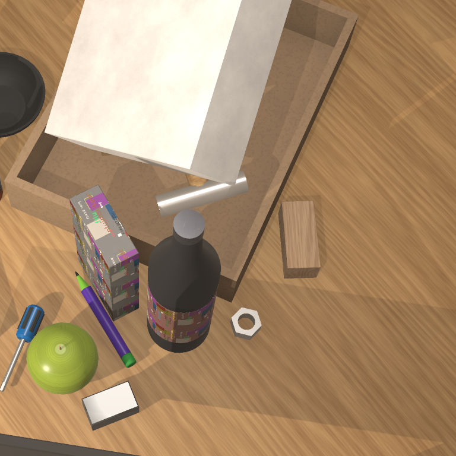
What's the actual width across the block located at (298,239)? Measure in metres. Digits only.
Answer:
0.04
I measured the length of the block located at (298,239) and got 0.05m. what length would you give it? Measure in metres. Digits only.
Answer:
0.05
